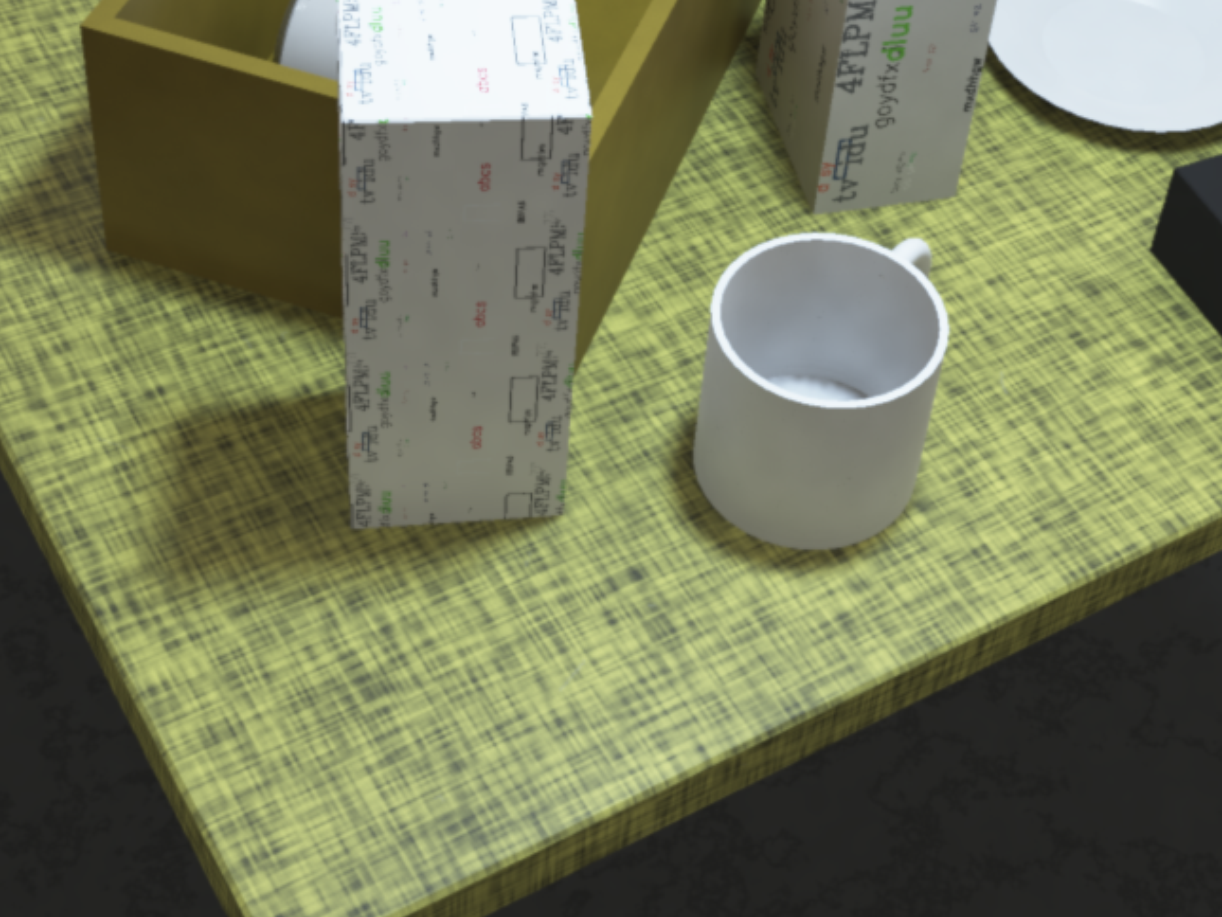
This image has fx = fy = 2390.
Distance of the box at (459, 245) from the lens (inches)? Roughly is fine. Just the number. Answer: 32
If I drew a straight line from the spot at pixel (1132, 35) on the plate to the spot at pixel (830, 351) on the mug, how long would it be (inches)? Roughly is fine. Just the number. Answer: 11
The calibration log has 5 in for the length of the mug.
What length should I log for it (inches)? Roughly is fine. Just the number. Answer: 5
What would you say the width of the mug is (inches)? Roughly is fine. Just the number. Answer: 4
